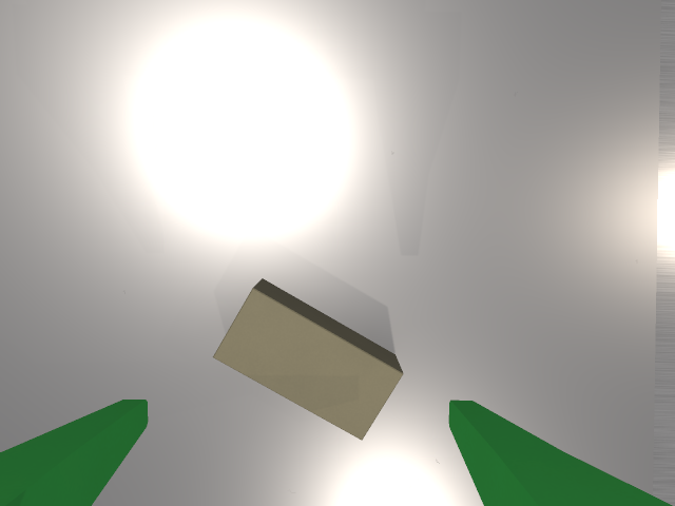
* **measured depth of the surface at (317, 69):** 17 cm
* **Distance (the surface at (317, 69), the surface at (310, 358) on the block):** 11 cm
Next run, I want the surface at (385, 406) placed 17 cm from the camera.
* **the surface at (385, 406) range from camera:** 19 cm
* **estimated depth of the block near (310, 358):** 16 cm
